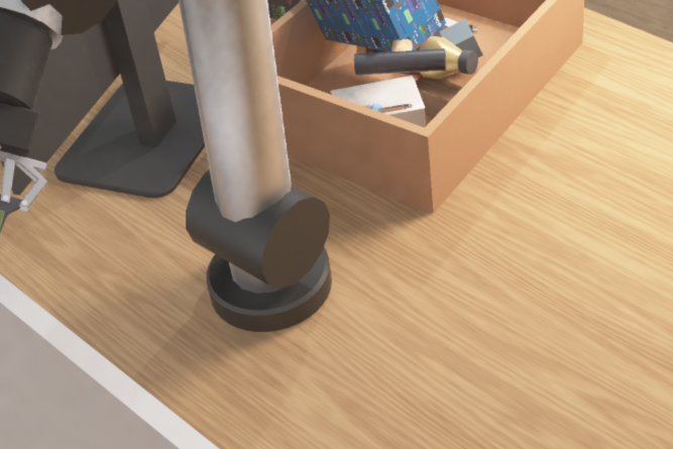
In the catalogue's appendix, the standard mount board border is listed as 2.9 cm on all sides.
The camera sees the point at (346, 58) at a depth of 165.5 cm.
